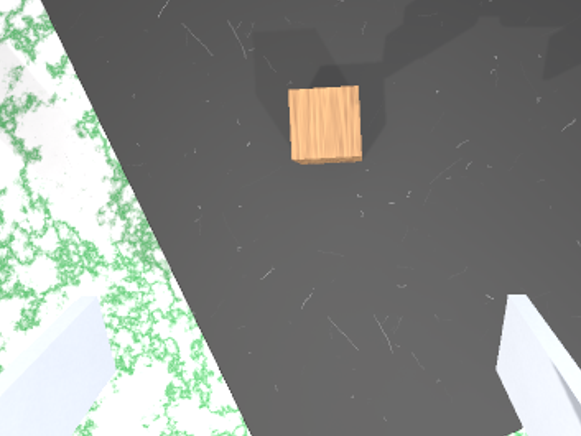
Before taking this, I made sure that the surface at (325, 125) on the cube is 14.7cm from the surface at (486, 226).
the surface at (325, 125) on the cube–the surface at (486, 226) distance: 14.7cm
